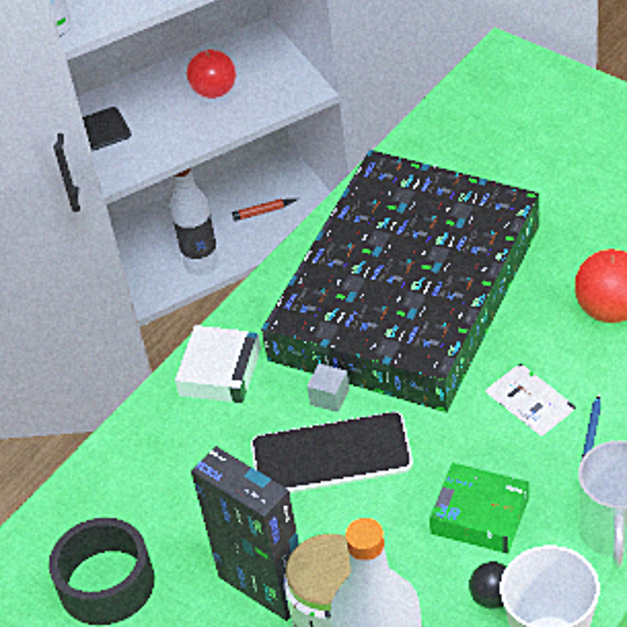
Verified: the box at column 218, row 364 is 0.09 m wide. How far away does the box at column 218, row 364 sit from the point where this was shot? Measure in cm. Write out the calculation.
True span = 9.0 cm (your figure)
Opposite edges: (184, 359), (253, 368)
Span in pixels = sqrt((253 - 184)^2 + (368 - 359)^2) = 70 px
Focal length: about 1770 px
Distance = focal length * true span / span in pixels = 1770 * 9.0 / 70 = 227.6 cm
